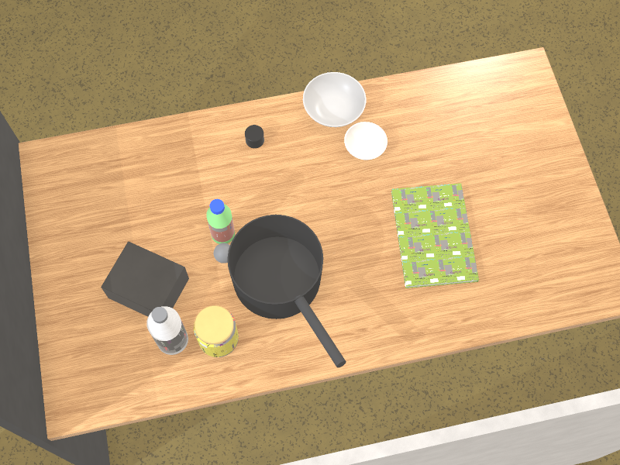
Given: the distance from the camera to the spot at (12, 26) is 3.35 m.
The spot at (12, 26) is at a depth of 3.35 m.
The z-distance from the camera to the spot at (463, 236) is 2.2 m.
